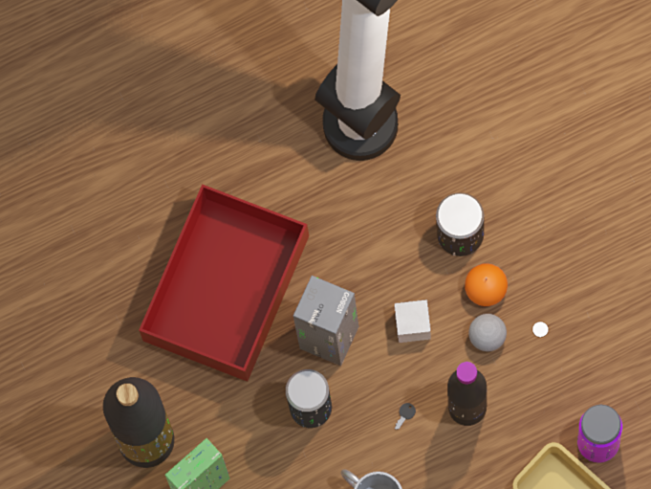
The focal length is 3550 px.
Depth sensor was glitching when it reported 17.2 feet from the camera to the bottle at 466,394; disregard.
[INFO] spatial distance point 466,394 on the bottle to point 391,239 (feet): 1.2
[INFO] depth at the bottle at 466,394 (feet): 17.6
